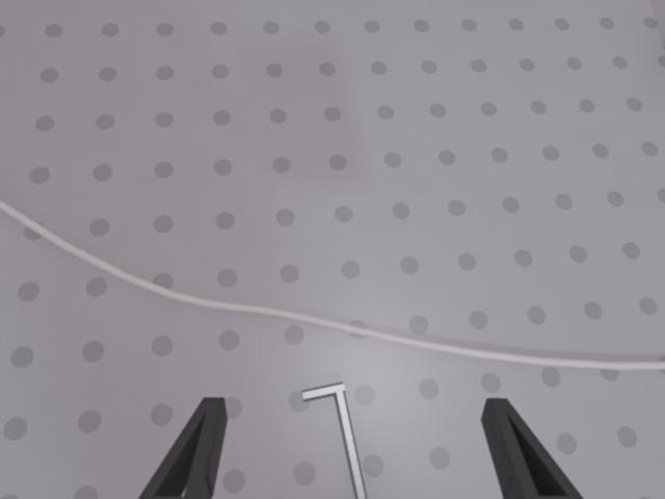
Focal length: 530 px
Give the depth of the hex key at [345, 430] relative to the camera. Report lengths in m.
0.192
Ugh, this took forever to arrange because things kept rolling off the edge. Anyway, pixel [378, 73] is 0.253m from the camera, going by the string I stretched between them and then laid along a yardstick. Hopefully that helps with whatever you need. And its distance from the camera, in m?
0.253
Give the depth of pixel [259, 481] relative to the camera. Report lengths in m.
0.187
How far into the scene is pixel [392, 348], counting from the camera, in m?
0.208
